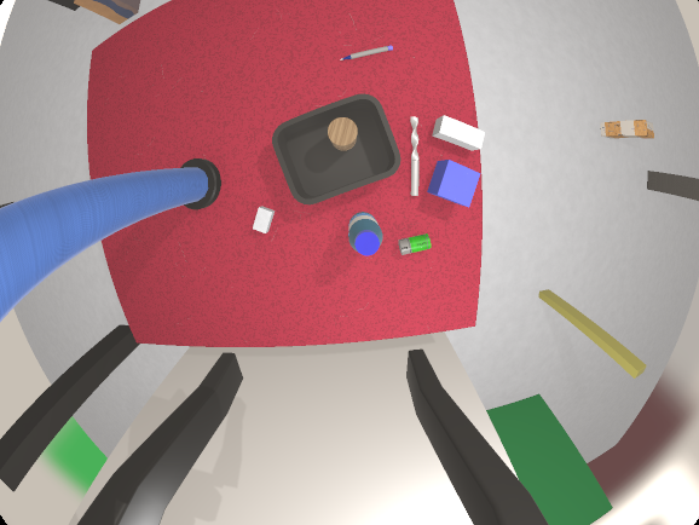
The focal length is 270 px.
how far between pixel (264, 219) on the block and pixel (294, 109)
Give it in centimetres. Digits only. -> 18.8
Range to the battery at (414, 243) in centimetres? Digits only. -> 42.5
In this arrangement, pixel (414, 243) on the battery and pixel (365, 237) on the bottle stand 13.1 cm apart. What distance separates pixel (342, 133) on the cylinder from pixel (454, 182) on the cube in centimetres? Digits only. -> 17.4
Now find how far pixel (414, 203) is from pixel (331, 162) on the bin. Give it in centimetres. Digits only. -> 15
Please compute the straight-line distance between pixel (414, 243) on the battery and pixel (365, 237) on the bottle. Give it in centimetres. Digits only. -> 13.1
